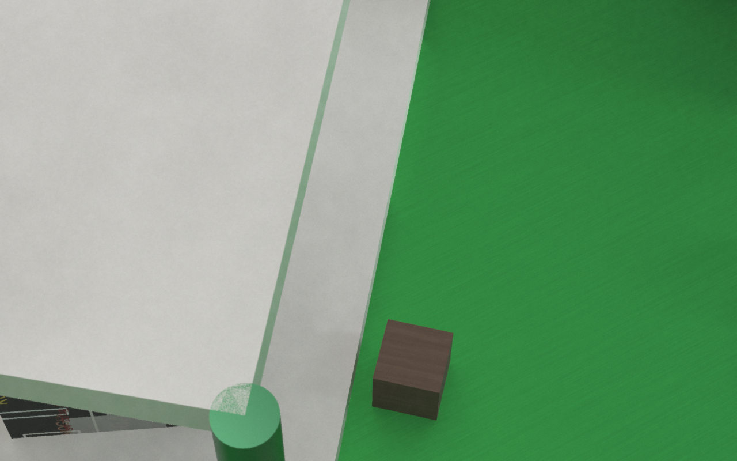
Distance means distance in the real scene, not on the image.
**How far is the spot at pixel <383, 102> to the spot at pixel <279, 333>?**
5 inches.

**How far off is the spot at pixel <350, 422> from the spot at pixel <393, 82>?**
6.6 inches.

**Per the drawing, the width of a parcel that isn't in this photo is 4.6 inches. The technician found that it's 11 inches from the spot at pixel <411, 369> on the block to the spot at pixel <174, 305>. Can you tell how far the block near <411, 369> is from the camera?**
25.6 inches.

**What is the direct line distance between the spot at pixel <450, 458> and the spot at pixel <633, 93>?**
8.3 inches.

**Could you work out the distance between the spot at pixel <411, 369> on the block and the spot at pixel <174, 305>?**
11 inches.

